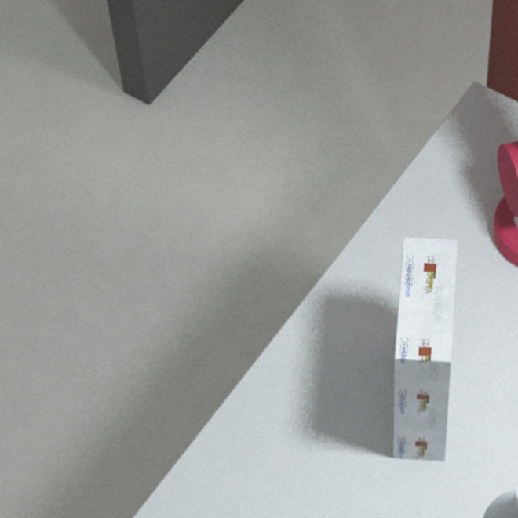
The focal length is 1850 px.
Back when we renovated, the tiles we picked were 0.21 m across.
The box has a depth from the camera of 1.92 m.
